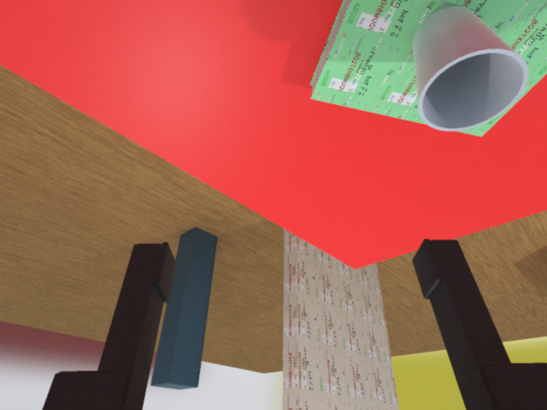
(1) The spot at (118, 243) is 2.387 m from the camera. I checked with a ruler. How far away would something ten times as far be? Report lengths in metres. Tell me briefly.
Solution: That comes to 23.87 m.
